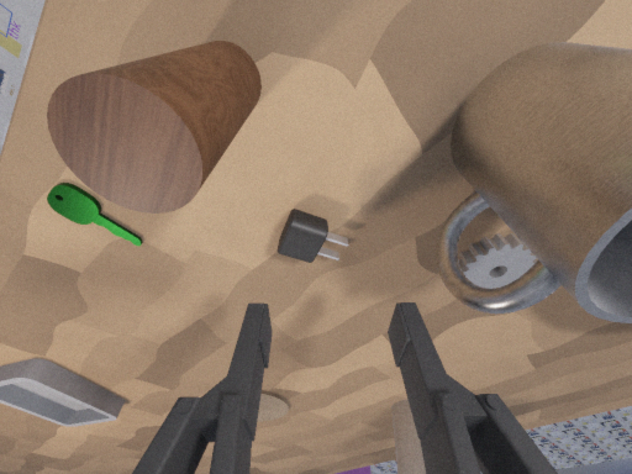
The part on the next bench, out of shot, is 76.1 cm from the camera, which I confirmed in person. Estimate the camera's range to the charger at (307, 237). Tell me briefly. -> It's 15.6 cm away.
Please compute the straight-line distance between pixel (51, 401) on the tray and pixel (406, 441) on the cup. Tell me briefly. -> The distance is about 42.8 cm.
